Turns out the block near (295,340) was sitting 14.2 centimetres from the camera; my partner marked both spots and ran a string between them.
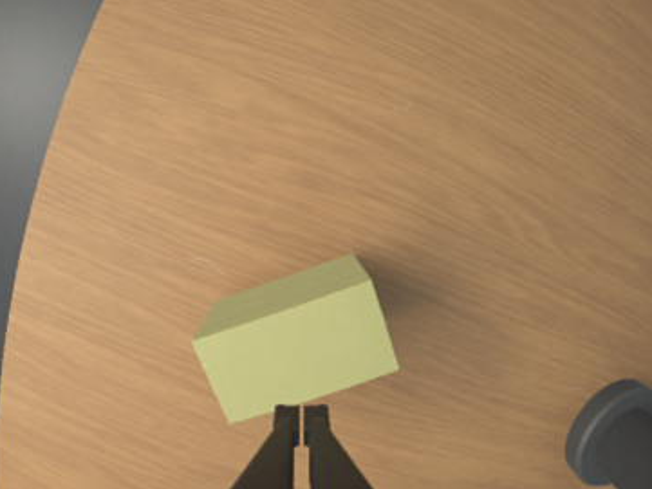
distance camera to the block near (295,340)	14.2 centimetres.
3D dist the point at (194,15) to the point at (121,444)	20.1 centimetres.
